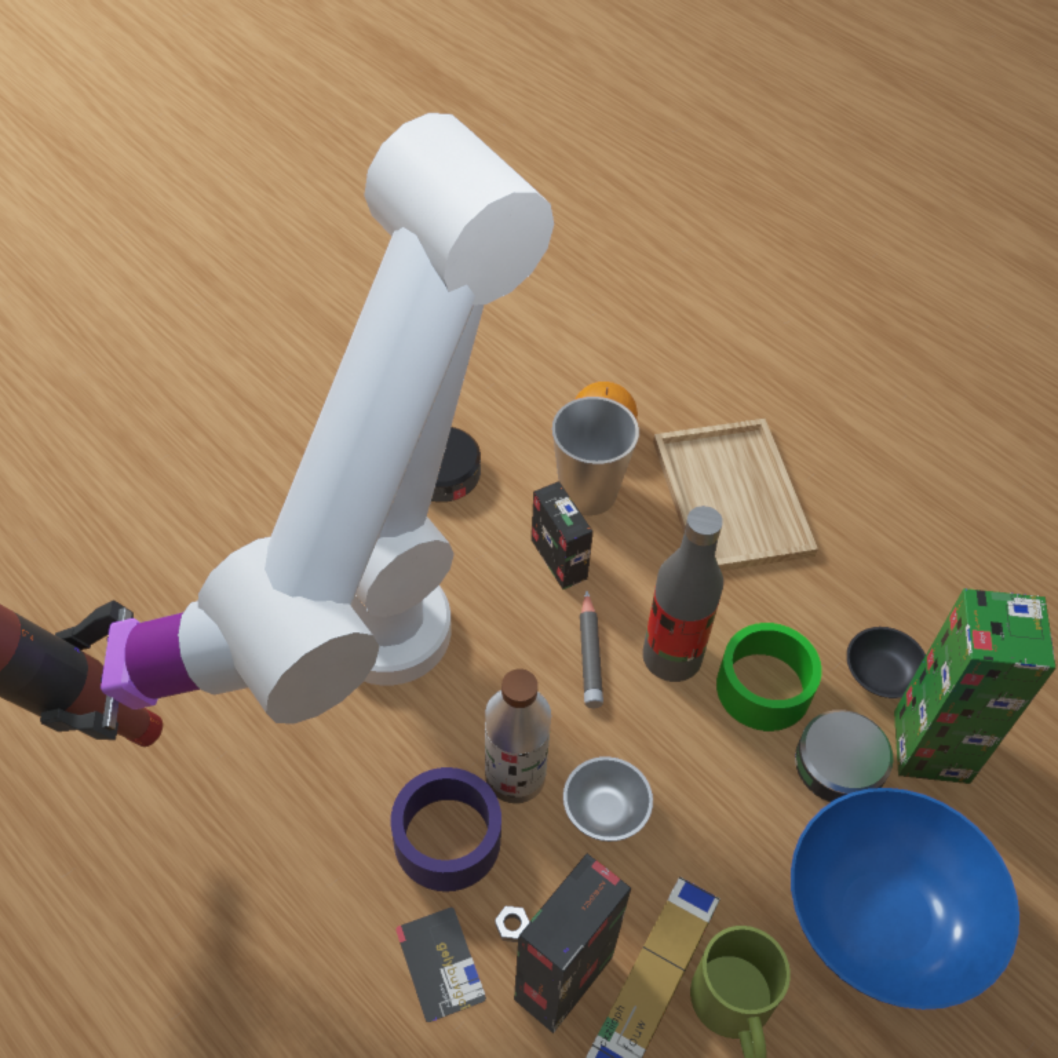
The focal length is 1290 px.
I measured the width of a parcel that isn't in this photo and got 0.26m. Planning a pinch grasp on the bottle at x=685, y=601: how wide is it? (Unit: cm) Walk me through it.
Distance ≈ 115.5 cm
Edges: (656, 585), (718, 602)
Span in the image = √((718 - 656)² + (602 - 585)²) = 64 px
Physical span = distance × span in the image / focal length = 115.5 × 64 / 1290 = 5.7 cm
